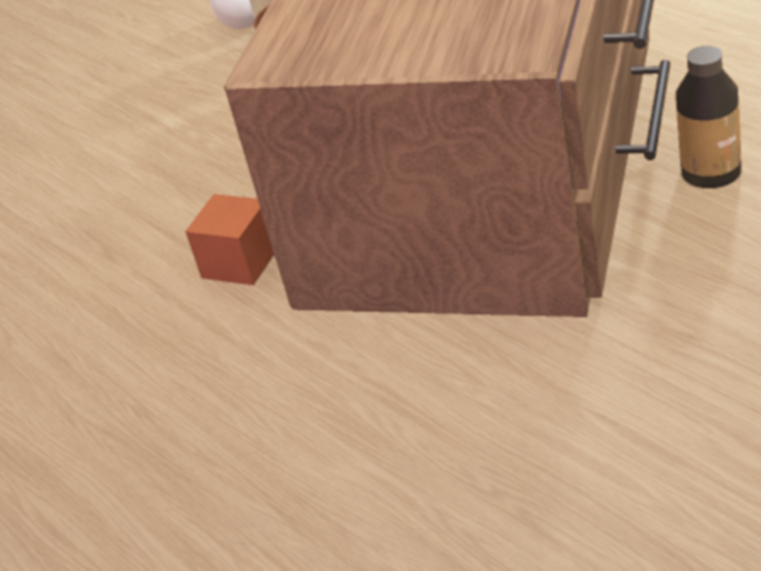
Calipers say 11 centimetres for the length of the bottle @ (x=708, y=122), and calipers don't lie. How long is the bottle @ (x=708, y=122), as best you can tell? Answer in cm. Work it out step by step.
Actual size ~ 11.0 cm, as given
Answer: 11.0 cm
